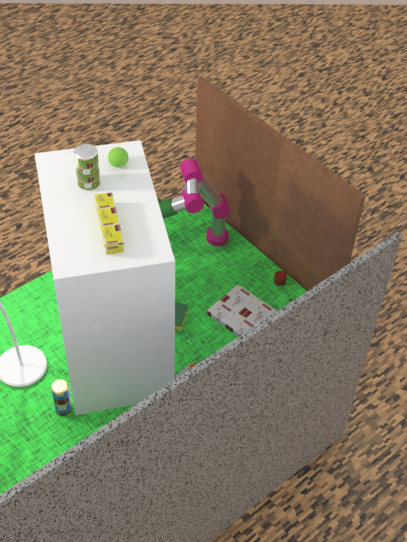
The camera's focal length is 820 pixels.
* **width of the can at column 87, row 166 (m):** 0.06
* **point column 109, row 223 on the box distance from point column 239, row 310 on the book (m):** 0.82
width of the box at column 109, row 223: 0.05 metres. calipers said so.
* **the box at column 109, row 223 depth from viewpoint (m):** 2.16
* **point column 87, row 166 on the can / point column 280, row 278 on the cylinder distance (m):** 0.95
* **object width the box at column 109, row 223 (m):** 0.05
